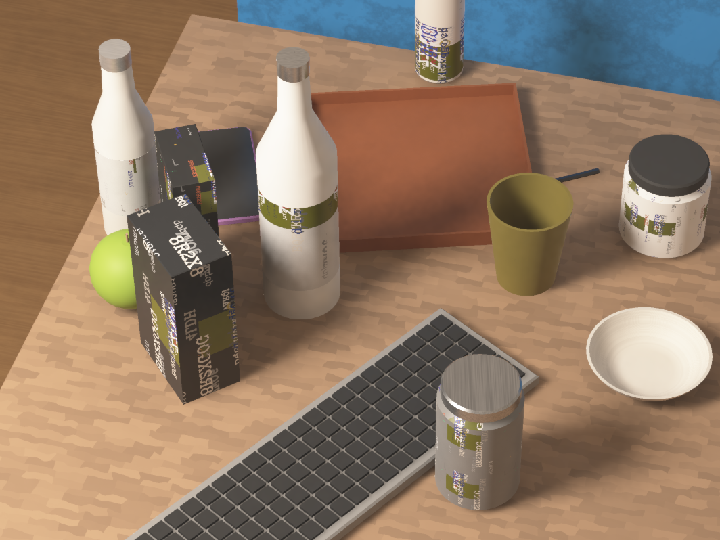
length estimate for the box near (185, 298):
0.2 m.
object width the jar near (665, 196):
0.09 m.
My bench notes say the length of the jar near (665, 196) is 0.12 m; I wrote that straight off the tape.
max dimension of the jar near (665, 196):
0.12 m.
